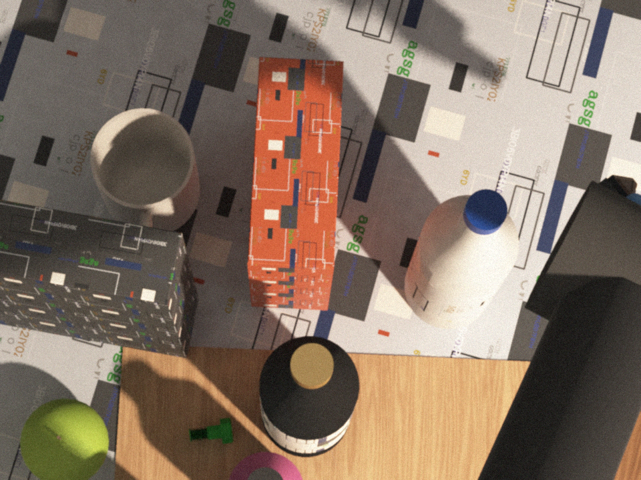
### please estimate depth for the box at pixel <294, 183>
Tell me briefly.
Looks like 138.7 cm.

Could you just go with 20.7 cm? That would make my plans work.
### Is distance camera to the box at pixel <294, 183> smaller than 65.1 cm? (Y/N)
N.

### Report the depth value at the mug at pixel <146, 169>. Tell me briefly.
About 158.5 cm from the camera.

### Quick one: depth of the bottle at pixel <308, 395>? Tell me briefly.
129.9 cm from the camera.

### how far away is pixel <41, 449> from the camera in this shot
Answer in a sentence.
I'd say 147.3 cm.

